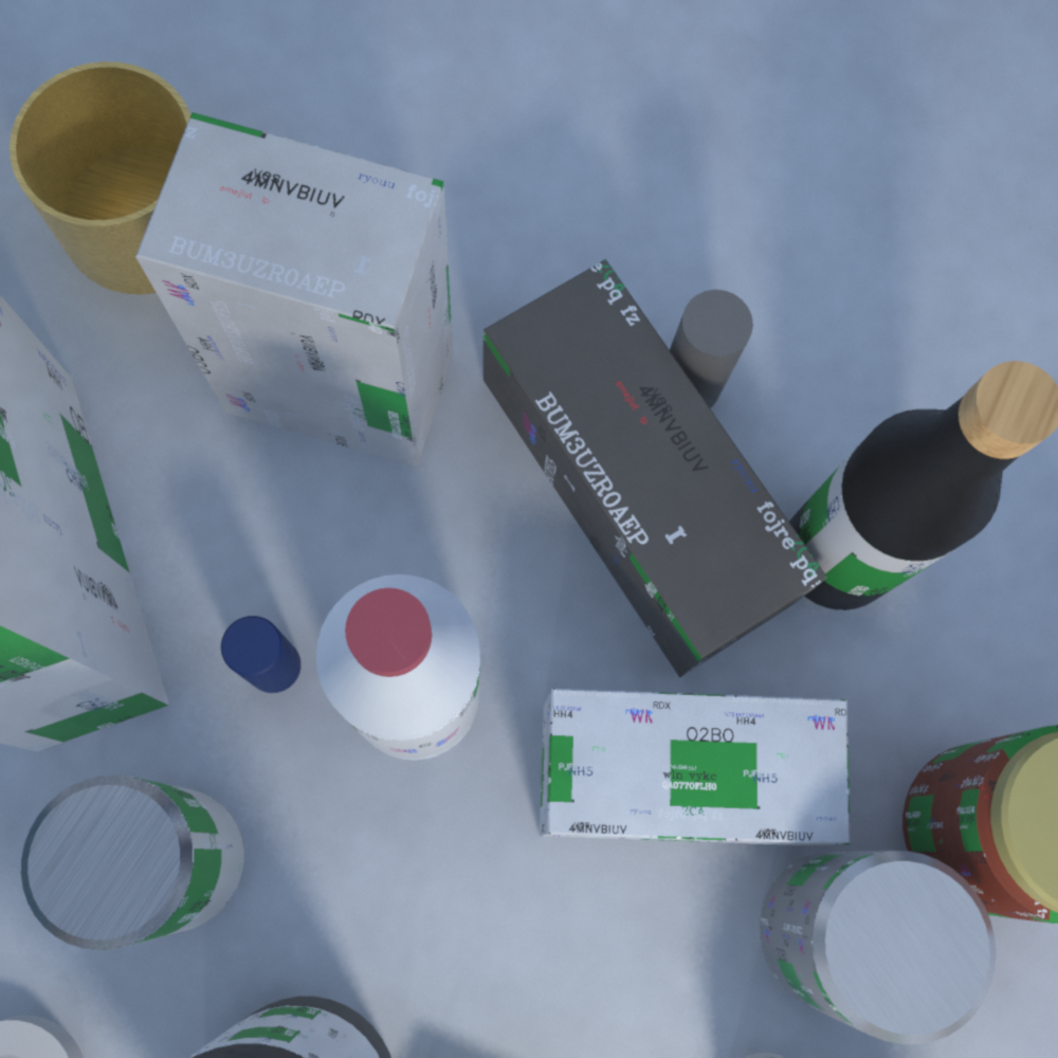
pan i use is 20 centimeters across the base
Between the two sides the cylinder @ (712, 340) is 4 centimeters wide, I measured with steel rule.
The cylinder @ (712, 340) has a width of 4 centimeters.
